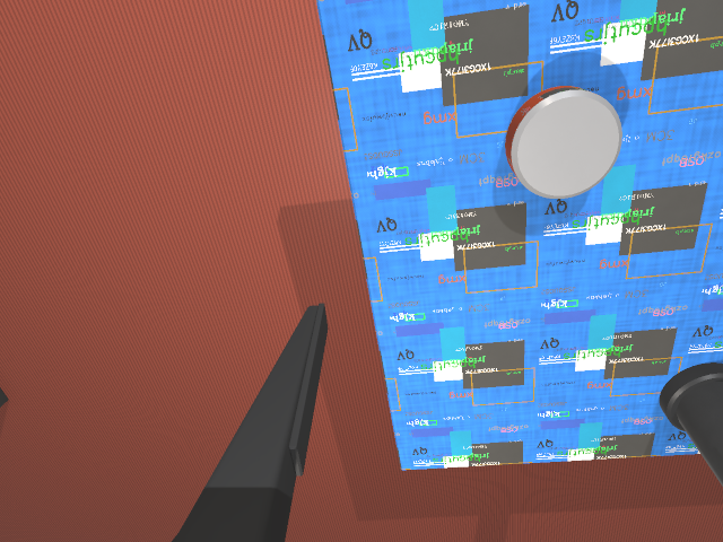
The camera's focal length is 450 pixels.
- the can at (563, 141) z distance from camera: 33.7 centimetres
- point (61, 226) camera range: 126.4 centimetres
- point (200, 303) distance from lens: 134.4 centimetres
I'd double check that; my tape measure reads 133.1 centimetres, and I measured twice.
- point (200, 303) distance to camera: 133.1 centimetres
